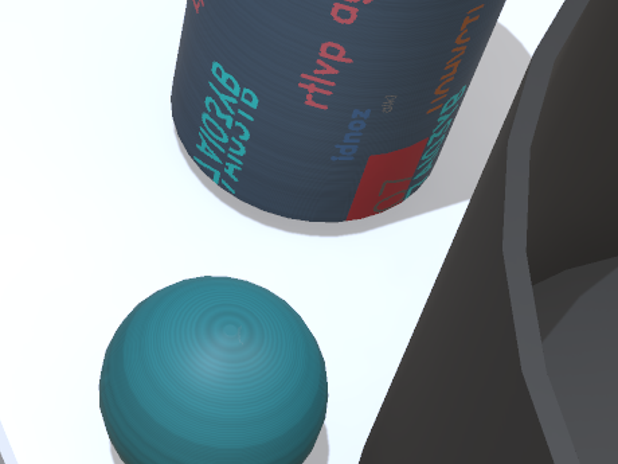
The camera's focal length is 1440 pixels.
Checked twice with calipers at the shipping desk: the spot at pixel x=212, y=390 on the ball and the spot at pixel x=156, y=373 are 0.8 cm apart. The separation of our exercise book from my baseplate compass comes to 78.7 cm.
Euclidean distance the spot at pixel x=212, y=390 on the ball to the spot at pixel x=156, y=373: 0.8 cm.
